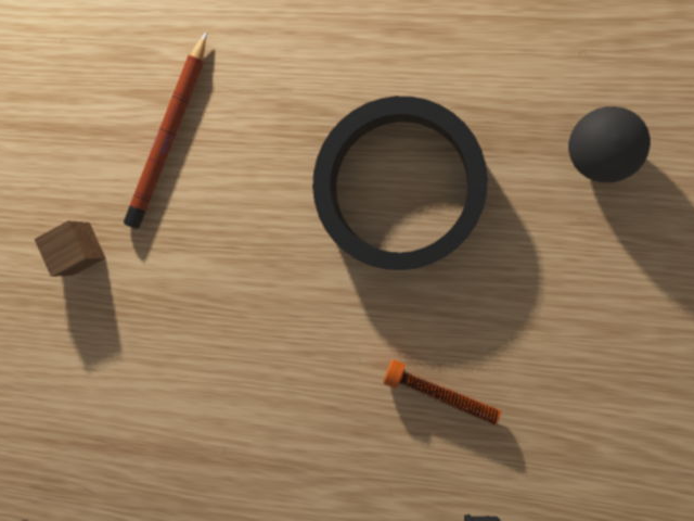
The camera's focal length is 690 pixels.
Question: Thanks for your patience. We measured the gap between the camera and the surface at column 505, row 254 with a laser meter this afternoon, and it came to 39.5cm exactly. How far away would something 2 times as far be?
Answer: 79cm

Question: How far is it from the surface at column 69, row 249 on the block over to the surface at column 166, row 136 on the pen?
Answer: 8.9cm

